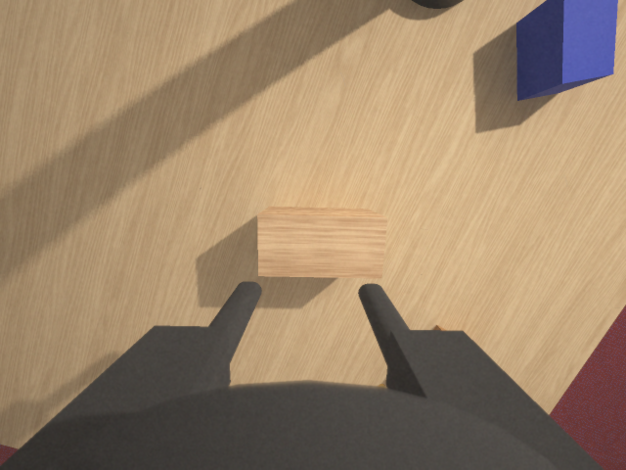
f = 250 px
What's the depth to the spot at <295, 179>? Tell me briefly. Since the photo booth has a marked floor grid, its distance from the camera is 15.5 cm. 15.5 cm from the camera.
